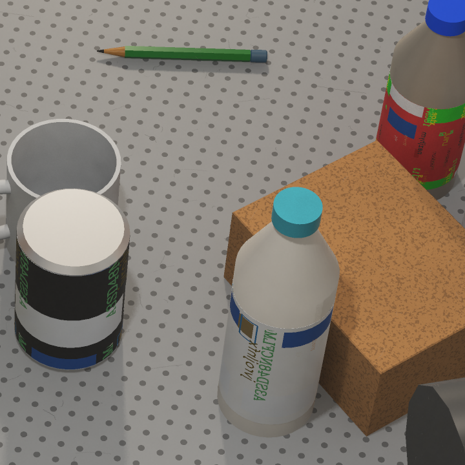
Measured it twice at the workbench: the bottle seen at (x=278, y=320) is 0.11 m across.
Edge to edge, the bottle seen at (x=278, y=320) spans 0.11 m.
